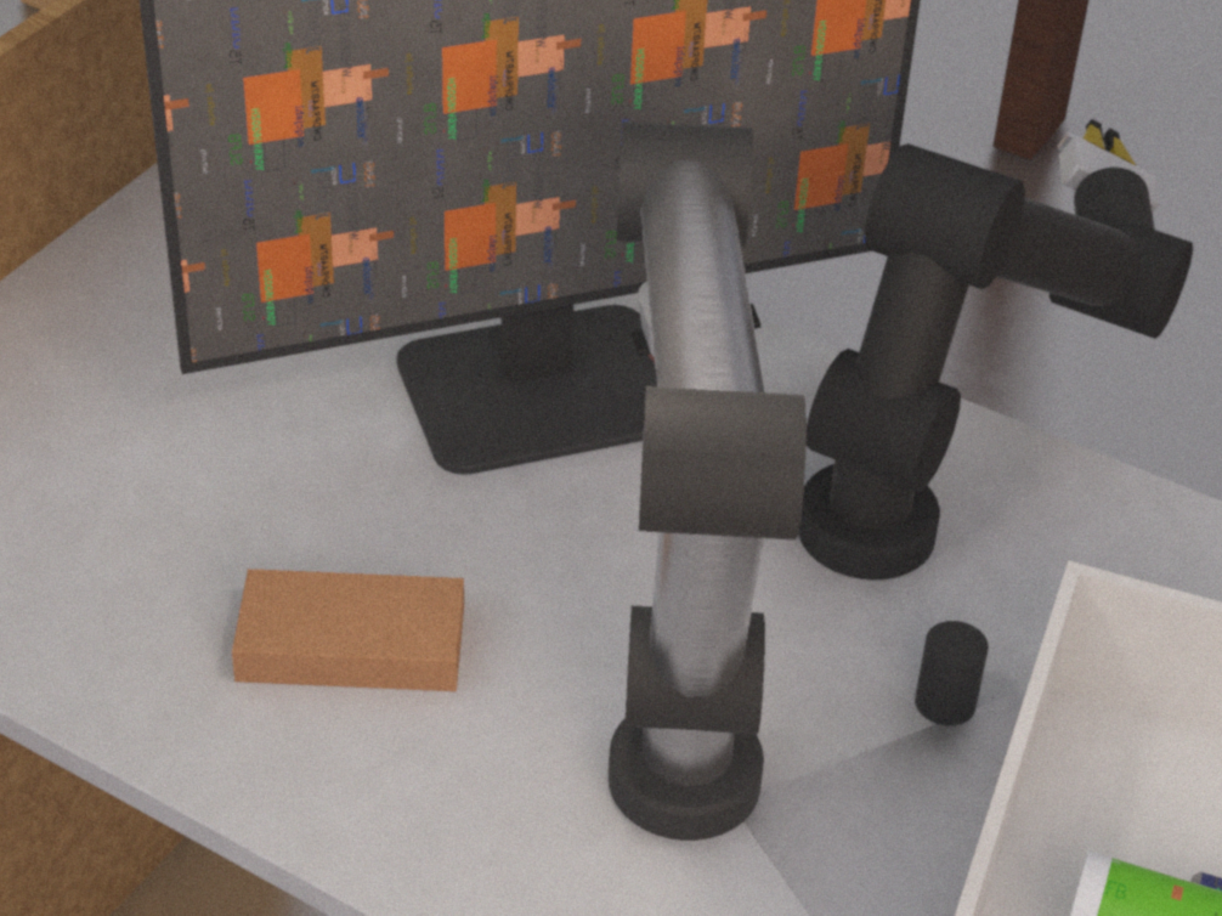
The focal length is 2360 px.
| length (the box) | 0.16 metres |
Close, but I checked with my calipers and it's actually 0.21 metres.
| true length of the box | 0.21 metres |
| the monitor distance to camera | 2.31 metres |
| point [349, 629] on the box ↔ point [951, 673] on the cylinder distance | 0.56 metres |
